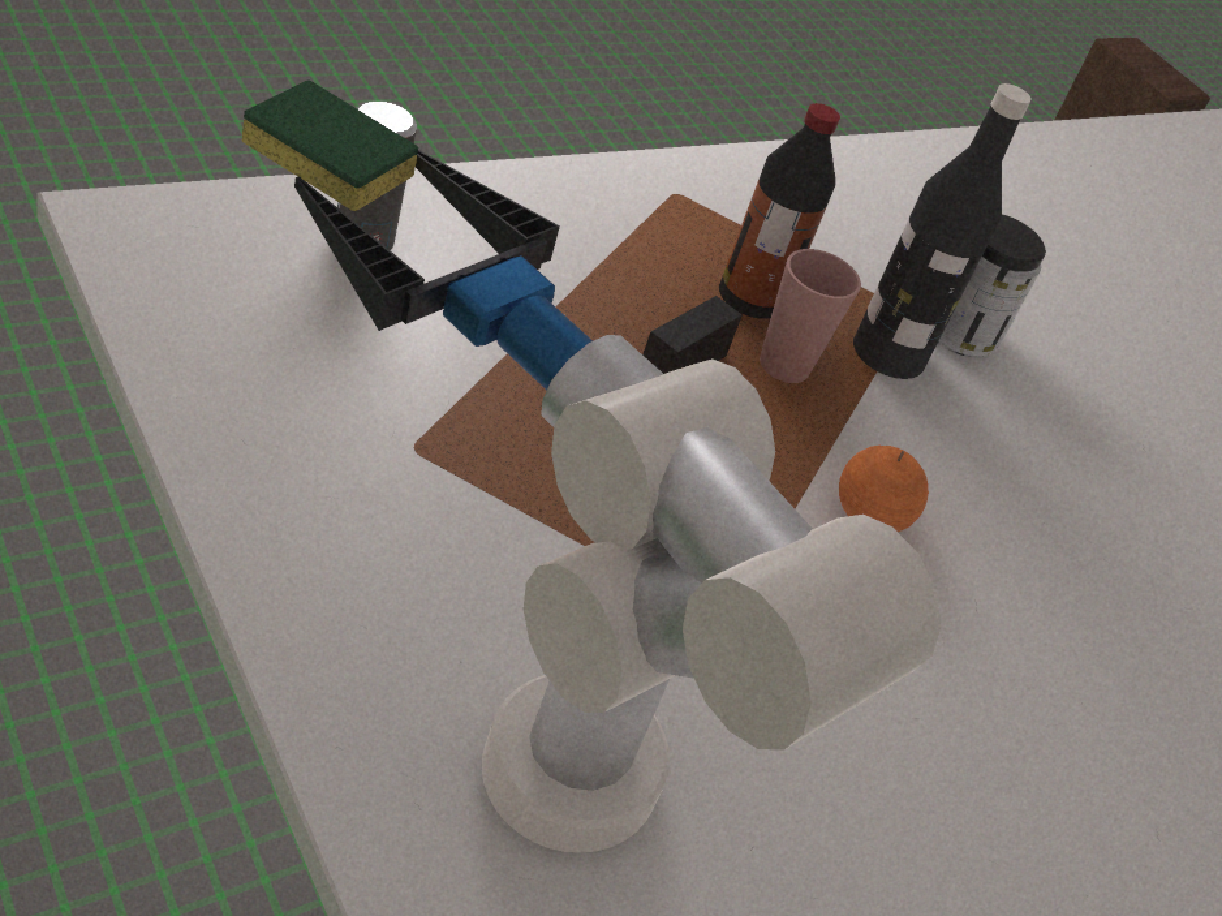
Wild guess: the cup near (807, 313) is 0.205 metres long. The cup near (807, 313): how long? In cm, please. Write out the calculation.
Distance from the camera ≈ 131.1 cm
Edge pixels: (772, 375), (833, 254)
Size in the image = √((833 - 772)² + (375 - 254)²) = 136 px
Focal length ≈ 1430 px
Real size = distance from the camera · size in the image / focal length = 131.1 · 136 / 1430 = 12.5 cm
